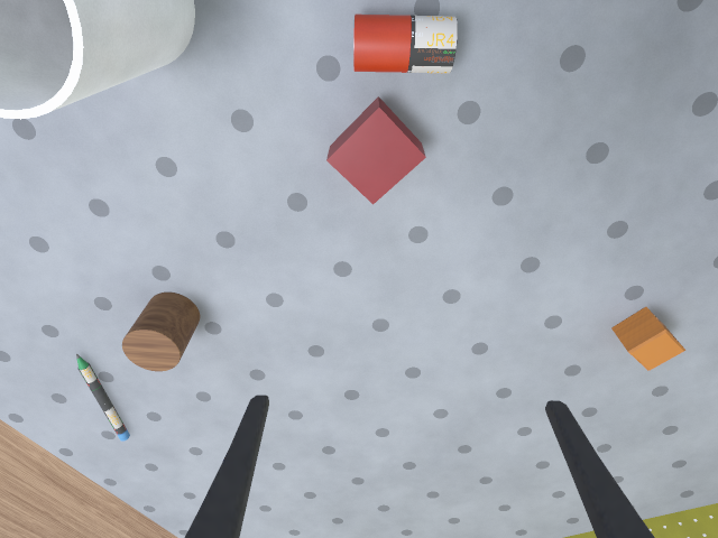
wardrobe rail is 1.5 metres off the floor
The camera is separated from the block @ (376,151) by 0.24 metres.
